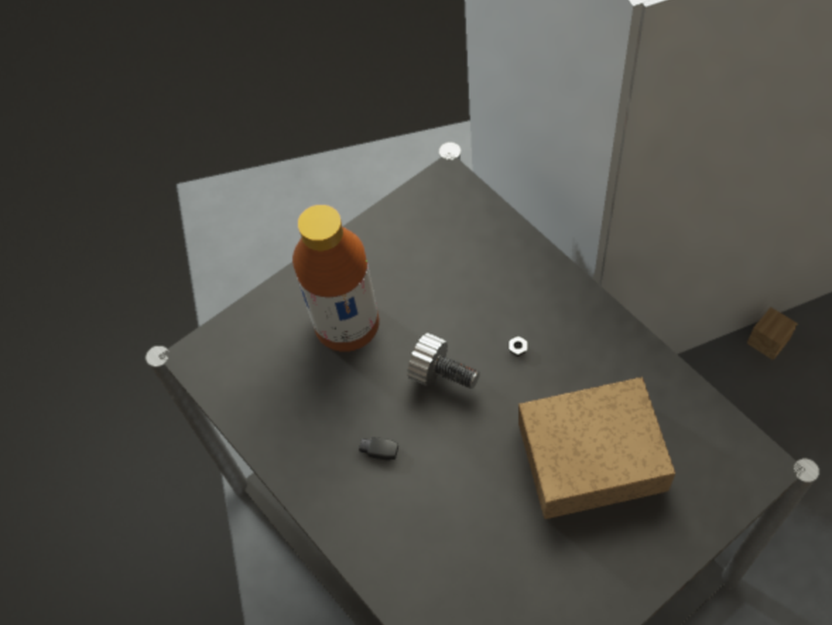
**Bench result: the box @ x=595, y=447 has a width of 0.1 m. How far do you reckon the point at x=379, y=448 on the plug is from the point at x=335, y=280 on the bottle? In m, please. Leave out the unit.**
0.13

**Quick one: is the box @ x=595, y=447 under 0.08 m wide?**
No

